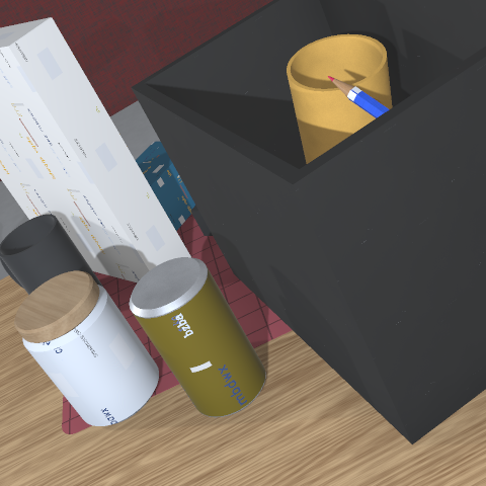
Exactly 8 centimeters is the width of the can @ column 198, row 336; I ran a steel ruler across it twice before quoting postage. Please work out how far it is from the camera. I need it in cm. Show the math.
Real size = 8.0 cm (your figure)
Edge pixels: (165, 360), (233, 315)
Size in the image = √((233 - 165)² + (360 - 315)²) = 82 px
Focal length ≈ 740 px
Depth = focal length · real size / size in the image = 740 · 8.0 / 82 = 72.2 cm
